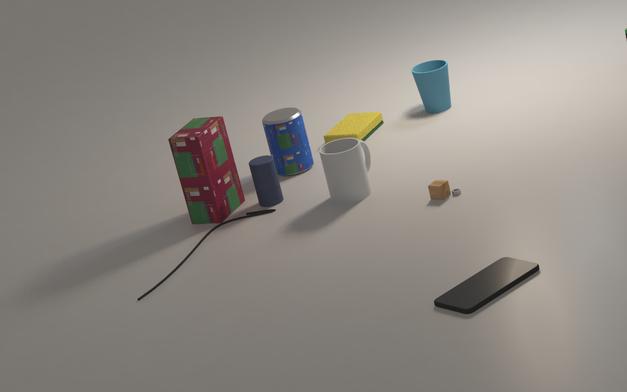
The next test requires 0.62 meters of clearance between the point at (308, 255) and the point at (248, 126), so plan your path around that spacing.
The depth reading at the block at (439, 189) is 2.91 meters.
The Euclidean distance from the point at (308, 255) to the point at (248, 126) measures 0.74 meters.
